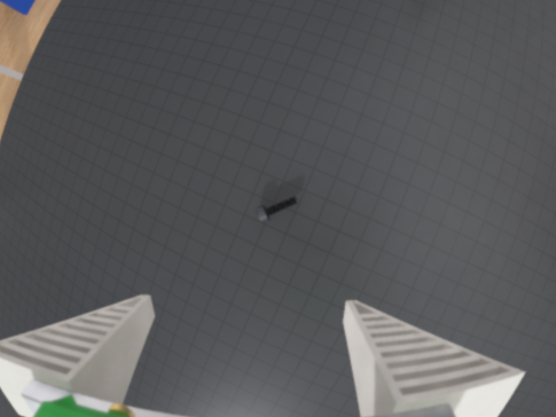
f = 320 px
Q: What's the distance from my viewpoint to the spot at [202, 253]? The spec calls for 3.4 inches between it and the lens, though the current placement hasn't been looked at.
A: Approx. 7.5 inches
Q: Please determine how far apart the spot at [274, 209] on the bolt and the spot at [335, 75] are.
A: Approx. 3.5 inches
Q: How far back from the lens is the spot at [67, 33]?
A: Approx. 8.4 inches
